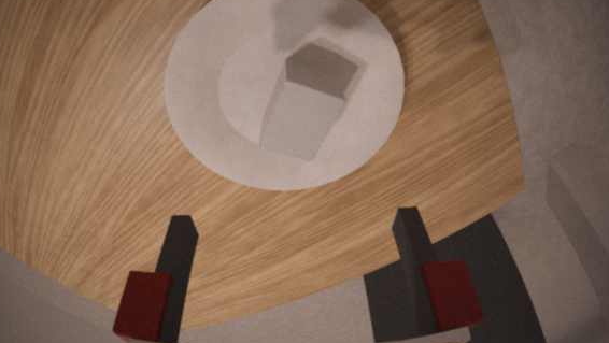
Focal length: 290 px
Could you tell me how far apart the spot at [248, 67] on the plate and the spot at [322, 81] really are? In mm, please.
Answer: about 59 mm
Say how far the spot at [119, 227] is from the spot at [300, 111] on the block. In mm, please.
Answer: about 323 mm
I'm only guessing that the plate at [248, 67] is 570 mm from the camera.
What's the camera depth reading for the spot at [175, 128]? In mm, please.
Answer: about 225 mm
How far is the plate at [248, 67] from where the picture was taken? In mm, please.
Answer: about 210 mm
